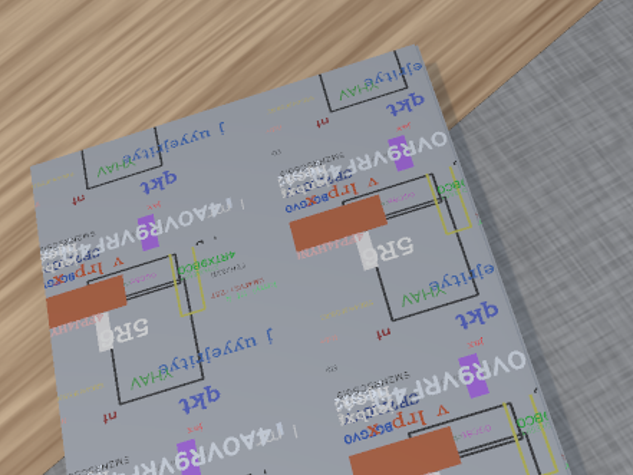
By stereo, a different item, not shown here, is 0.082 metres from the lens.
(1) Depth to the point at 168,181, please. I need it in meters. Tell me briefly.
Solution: Looks like 0.47 metres.
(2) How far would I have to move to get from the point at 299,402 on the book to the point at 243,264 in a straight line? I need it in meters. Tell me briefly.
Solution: Somewhere around 0.055 metres.
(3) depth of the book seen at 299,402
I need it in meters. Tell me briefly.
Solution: I'd estimate 0.411 metres.
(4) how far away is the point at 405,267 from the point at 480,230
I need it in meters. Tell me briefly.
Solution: Close to 0.026 metres.
